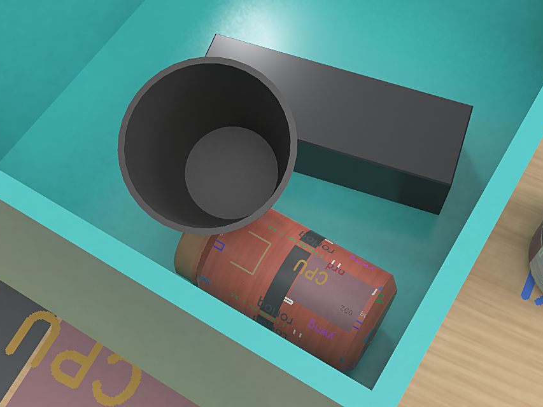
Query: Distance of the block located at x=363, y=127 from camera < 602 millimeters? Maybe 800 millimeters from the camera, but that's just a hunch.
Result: Yes.
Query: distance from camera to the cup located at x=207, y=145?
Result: Around 436 millimeters.
